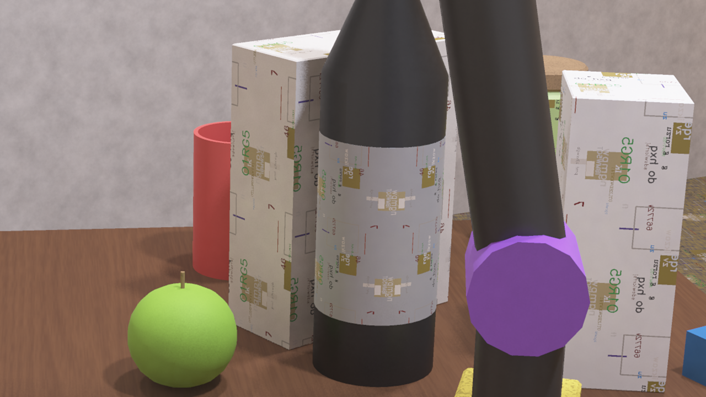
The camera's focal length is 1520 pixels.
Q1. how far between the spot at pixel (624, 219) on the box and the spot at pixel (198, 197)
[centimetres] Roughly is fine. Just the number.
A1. 33

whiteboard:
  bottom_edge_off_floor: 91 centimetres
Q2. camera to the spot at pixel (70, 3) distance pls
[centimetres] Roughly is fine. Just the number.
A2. 359

